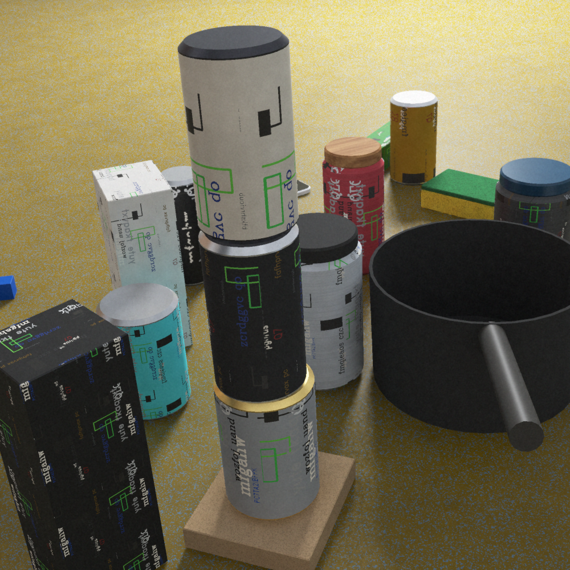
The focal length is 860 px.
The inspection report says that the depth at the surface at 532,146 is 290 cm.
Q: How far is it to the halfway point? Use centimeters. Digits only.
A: 145
